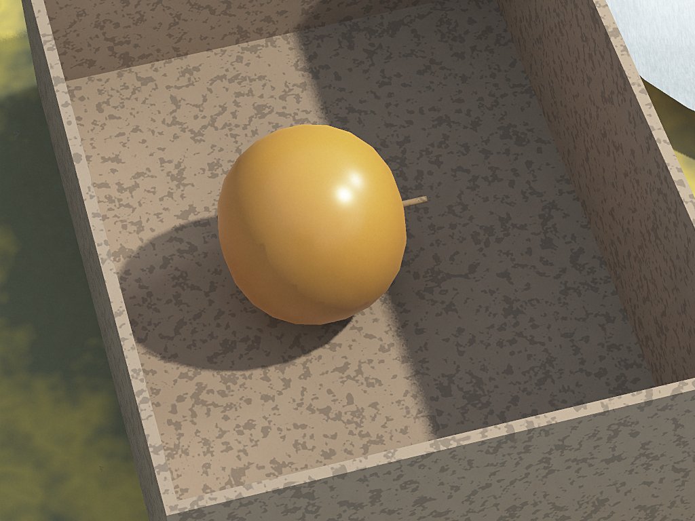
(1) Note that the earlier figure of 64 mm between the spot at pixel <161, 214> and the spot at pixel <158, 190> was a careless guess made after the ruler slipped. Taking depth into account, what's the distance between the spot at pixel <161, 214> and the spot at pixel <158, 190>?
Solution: around 12 mm
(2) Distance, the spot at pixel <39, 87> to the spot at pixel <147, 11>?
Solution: around 55 mm
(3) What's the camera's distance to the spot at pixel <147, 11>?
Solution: around 1076 mm
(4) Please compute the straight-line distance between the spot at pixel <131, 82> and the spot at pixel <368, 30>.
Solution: around 102 mm
